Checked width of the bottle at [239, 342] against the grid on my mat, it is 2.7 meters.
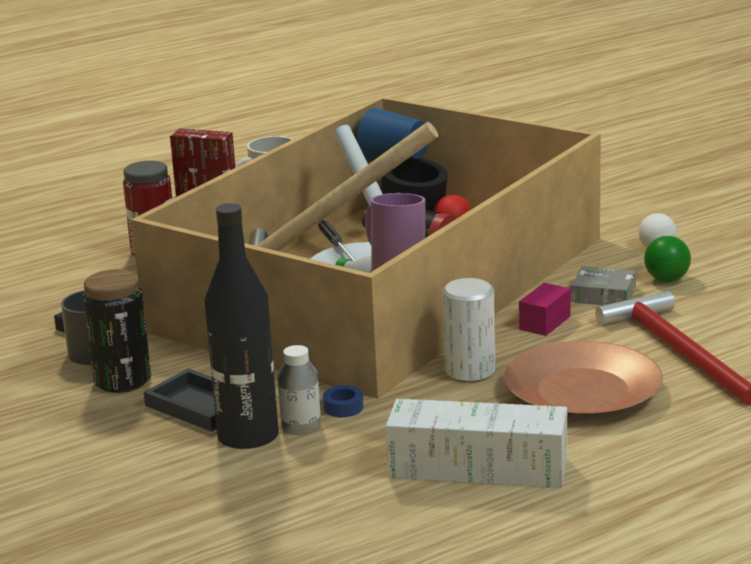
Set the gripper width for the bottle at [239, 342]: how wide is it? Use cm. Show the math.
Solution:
2.7 meters can't be right, so I'll go by the picture.
Distance: about 206.1 cm
Opposite edges: (207, 328), (269, 323)
Size in pixels = sqrt((269 - 207)^2 + (328 - 323)^2) = 62 px
Focal length: about 1730 px
Actual size = distance * size in pixels / focal length = 206.1 * 62 / 1730 = 7.4 cm
